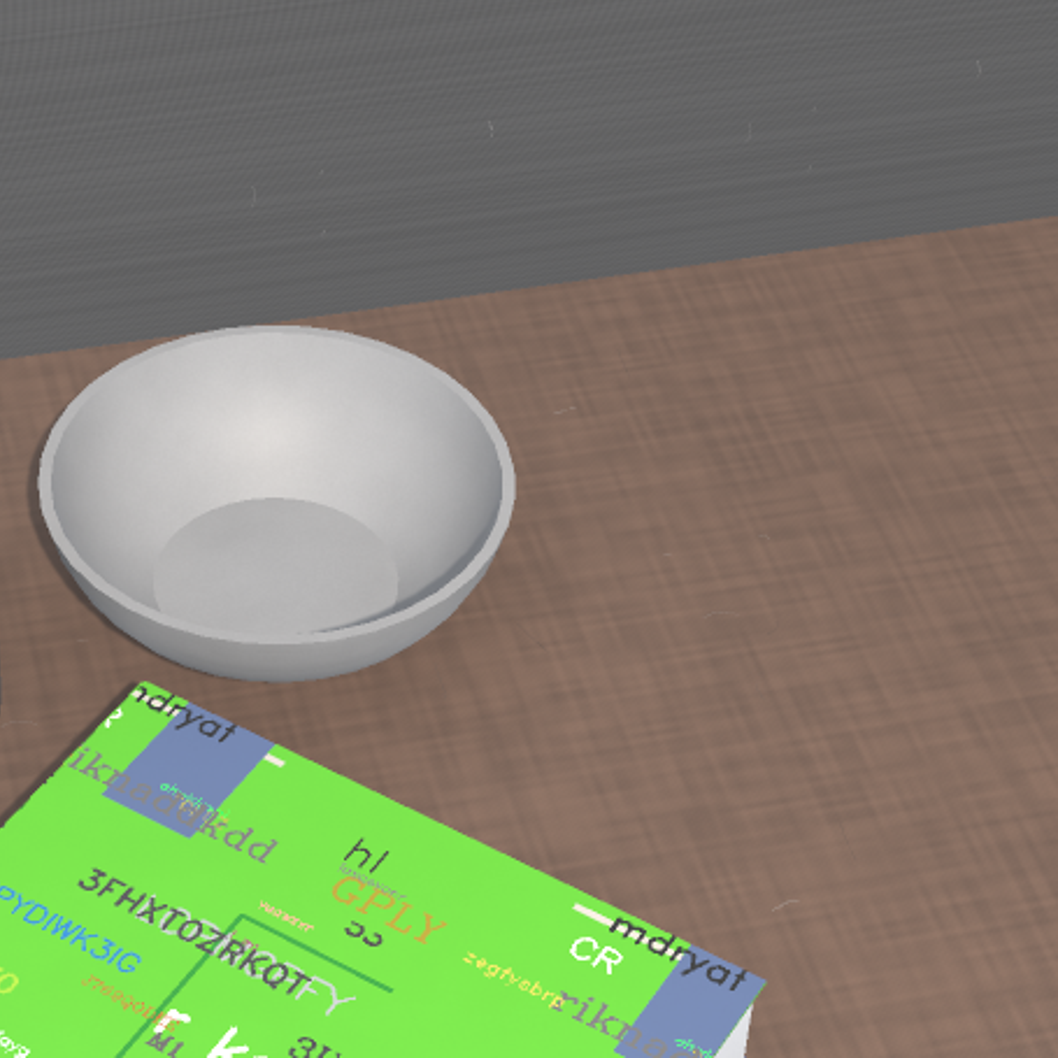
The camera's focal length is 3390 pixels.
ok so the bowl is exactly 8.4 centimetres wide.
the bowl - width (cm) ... 8.4
